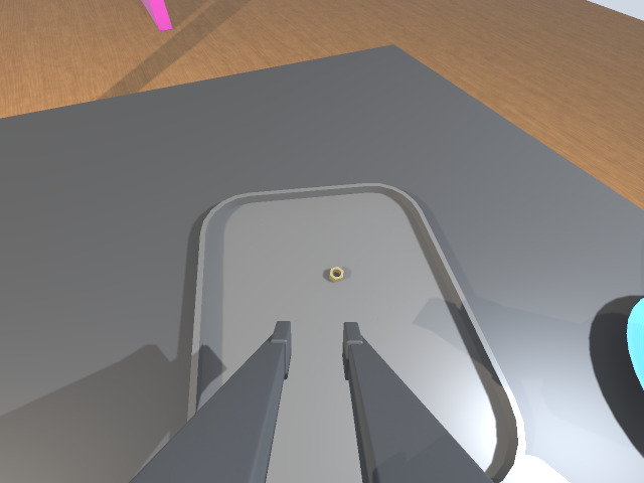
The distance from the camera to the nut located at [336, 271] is 21.1 centimetres.
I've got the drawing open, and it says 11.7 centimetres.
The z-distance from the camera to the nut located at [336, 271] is 11.7 centimetres.
